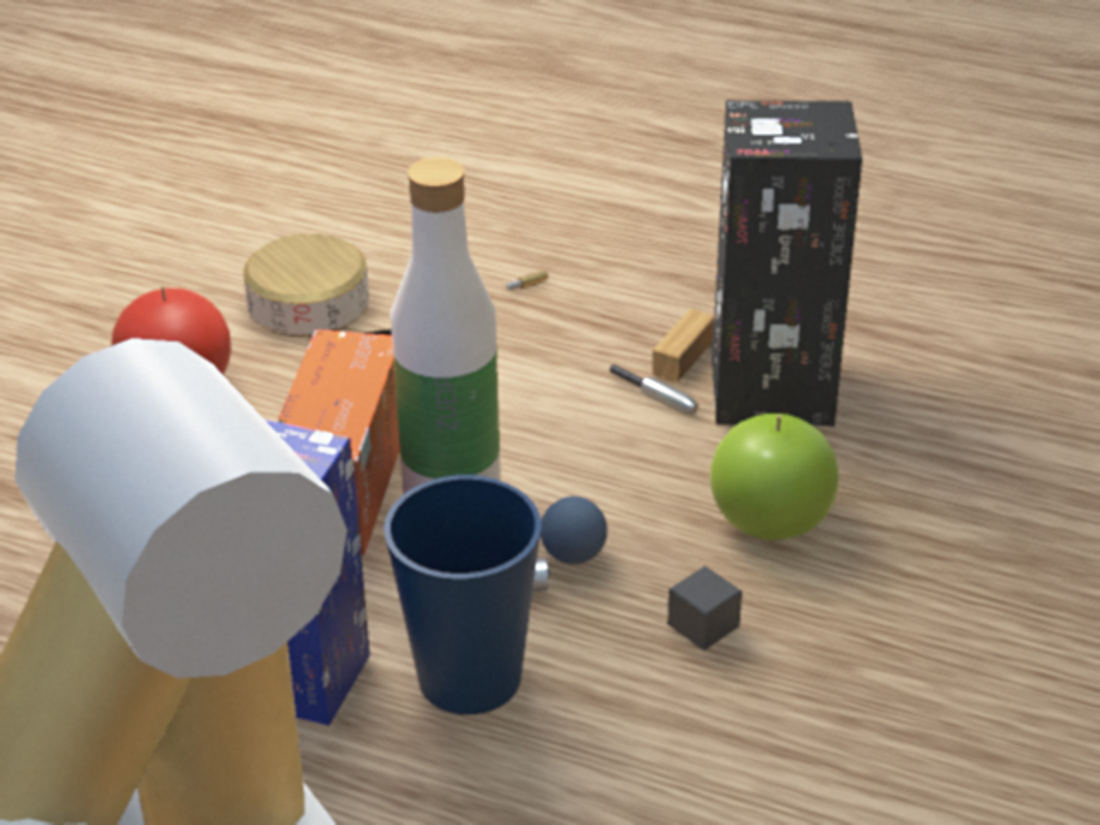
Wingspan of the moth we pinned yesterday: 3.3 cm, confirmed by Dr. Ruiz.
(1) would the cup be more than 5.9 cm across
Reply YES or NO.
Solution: YES
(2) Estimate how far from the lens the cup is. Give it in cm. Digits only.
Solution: 98
